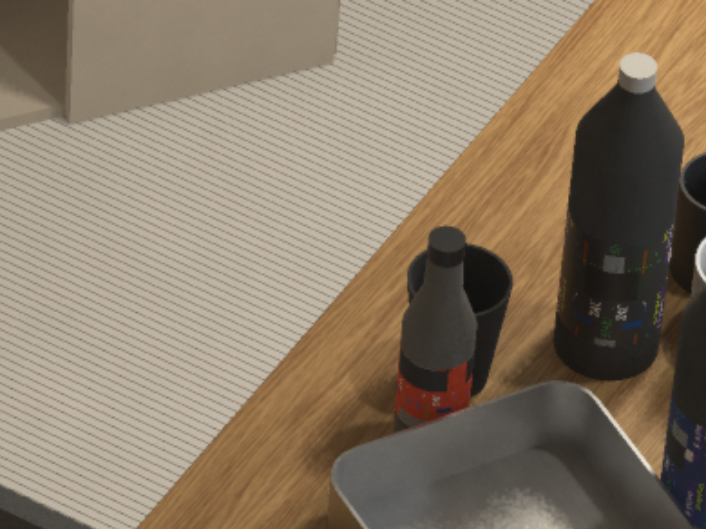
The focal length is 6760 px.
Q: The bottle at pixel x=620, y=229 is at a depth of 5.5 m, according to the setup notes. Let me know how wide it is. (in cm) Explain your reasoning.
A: Depth: about 550.0 cm (as stated)
Edges: (568, 210), (674, 223)
Size in pixels = sqrt((674 - 568)^2 + (223 - 210)^2) = 107 px
True size = depth * size in pixels / focal length = 550.0 * 107 / 6760 = 8.7 cm
